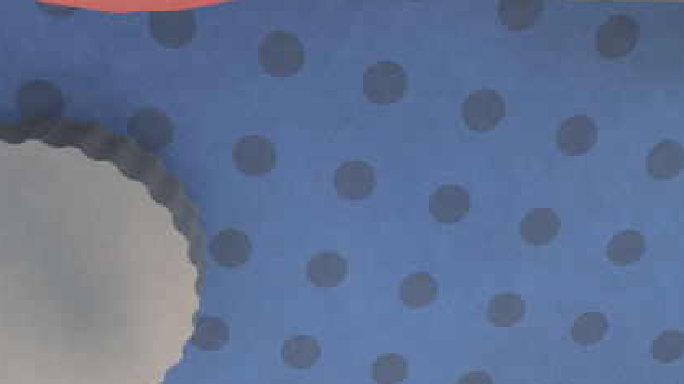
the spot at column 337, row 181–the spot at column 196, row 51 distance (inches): 1.5
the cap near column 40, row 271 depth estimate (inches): 5.2
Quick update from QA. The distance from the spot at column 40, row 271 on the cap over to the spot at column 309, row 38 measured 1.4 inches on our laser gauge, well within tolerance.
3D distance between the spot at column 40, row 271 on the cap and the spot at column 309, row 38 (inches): 1.4
